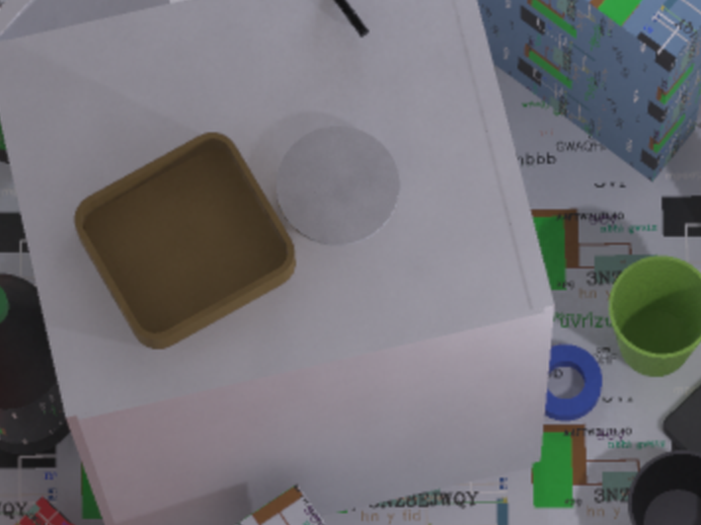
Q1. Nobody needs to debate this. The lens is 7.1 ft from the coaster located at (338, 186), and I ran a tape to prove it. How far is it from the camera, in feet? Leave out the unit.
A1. 7.1

